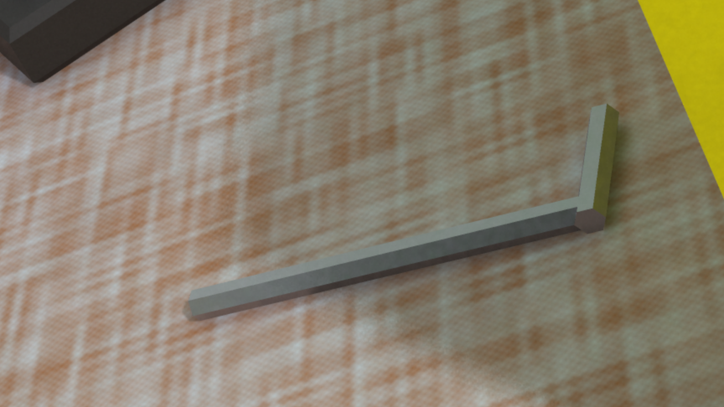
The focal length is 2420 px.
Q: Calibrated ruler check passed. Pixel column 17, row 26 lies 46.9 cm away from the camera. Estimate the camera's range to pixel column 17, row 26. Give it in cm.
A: It's 46.9 cm away.
